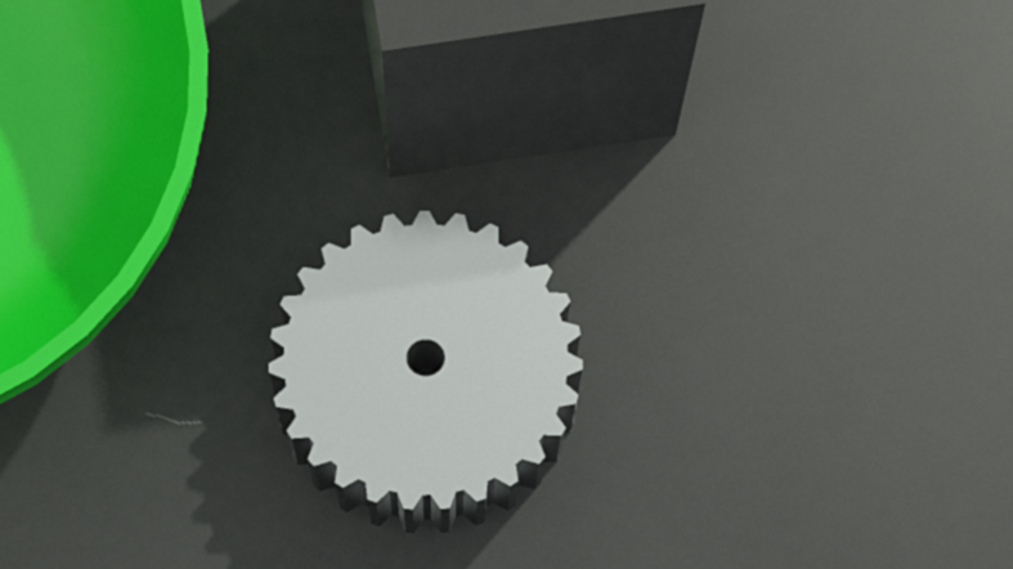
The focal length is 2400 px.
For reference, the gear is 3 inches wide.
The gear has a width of 3 inches.
